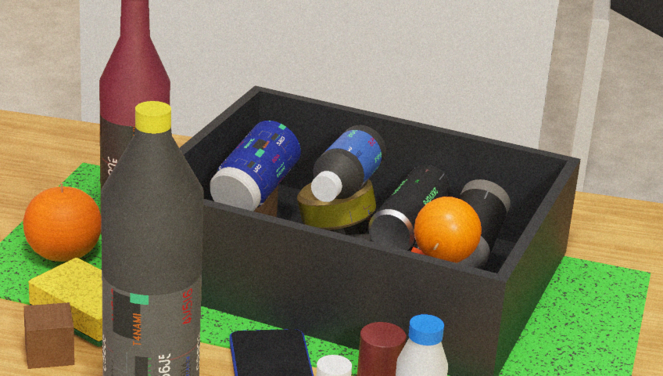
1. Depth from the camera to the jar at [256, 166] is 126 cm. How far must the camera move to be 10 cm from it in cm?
116
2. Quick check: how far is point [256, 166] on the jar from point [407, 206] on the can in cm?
14
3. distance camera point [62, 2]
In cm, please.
352
